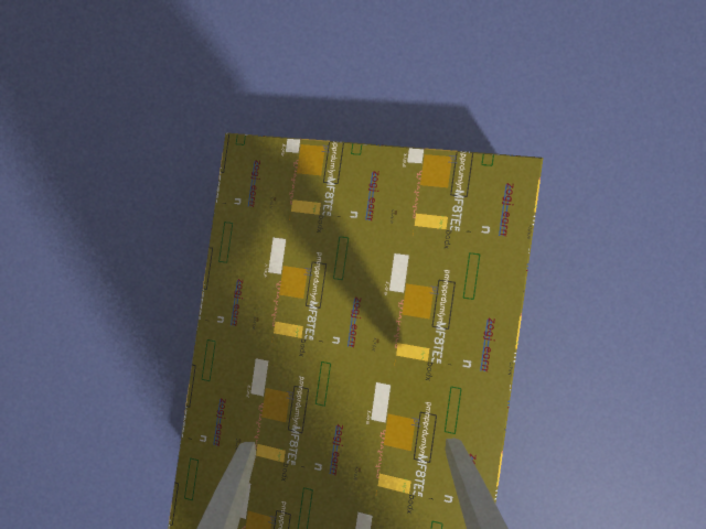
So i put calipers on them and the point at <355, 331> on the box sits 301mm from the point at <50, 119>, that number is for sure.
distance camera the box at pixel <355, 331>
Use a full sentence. The distance between the lens and the box at pixel <355, 331> is 192mm.
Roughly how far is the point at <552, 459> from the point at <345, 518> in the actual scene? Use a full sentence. A straight line from the point at <552, 459> to the point at <345, 518> would be 126mm long.
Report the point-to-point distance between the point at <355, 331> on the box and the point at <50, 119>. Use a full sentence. The direct distance between the point at <355, 331> on the box and the point at <50, 119> works out to 301mm.
